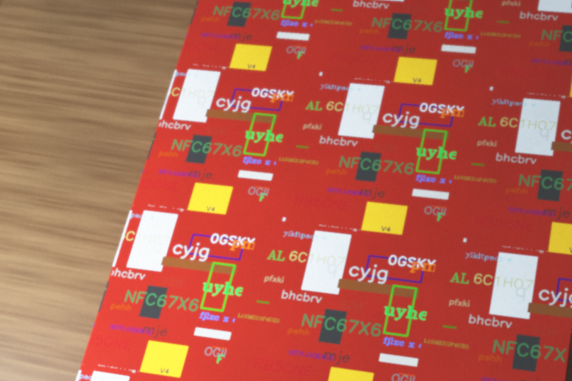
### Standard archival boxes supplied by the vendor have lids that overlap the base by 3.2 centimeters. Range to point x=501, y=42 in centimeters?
46.4 centimetres.

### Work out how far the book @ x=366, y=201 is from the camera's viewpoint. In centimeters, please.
43.8 centimetres.

